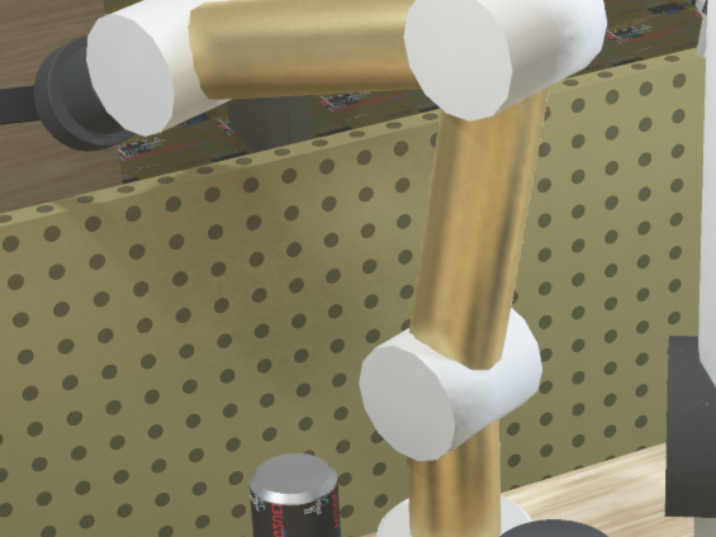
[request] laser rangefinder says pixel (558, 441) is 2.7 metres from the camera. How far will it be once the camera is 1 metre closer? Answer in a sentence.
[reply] Going by the figure you gave, it's 1.7 metres.
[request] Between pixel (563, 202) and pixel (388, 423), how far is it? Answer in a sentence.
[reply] From pixel (388, 423) to pixel (563, 202) it is 0.61 metres.
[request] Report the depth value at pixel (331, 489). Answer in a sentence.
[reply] The distance from the camera to pixel (331, 489) is 1.94 metres.
